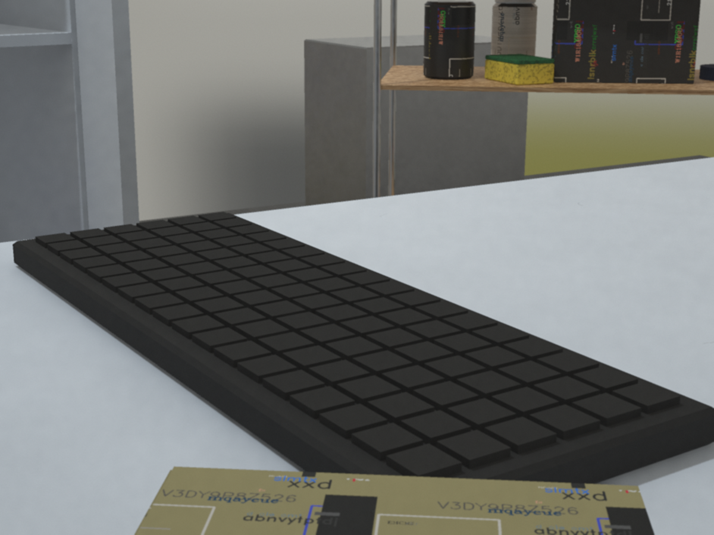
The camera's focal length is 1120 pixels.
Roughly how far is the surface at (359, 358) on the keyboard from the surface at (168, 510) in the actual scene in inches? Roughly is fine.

6 in.

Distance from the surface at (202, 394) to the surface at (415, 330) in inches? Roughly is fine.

4 in.

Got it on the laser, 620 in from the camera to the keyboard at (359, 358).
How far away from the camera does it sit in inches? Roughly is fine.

About 16 in, going by the photo. Is 620 in a typo?

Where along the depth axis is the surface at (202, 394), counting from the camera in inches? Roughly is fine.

17 in.

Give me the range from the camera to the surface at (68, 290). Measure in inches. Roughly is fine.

21 in.

